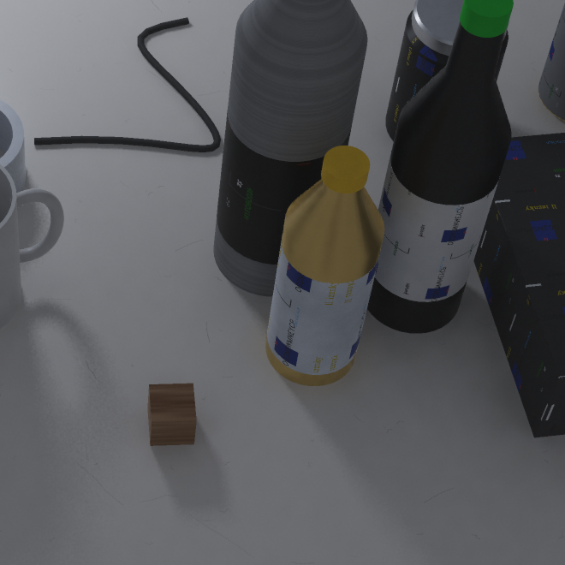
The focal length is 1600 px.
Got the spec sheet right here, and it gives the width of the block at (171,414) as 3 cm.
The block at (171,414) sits 102 cm from the camera.
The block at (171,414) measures 3 cm across.
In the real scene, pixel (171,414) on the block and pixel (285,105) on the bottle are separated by 21 cm, point to point.
